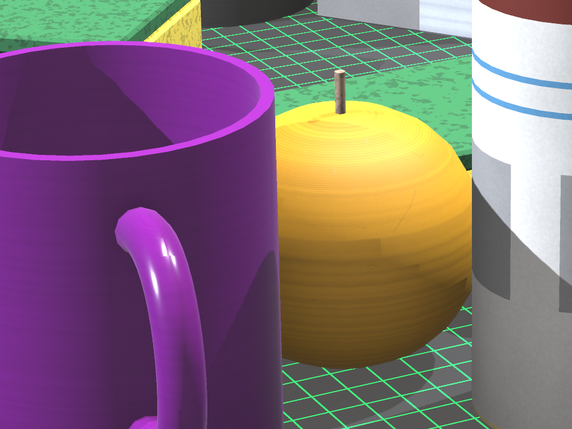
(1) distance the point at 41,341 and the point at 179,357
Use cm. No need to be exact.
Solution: 5
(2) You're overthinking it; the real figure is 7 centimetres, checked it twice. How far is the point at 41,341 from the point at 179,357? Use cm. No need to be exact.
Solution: 7
